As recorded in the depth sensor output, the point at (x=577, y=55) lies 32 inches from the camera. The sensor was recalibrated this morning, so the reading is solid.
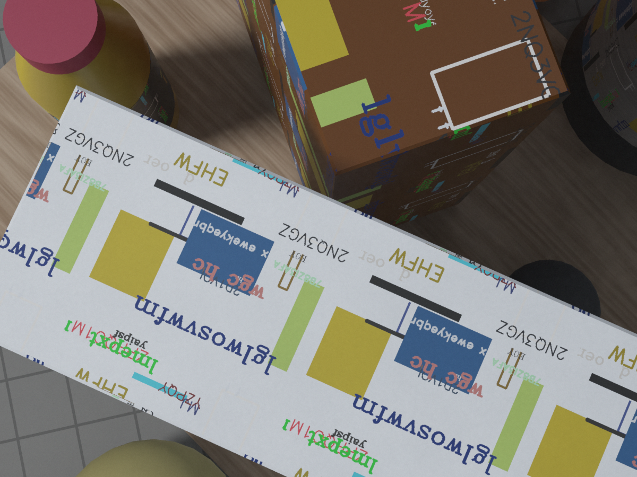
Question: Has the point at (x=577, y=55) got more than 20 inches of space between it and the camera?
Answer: yes

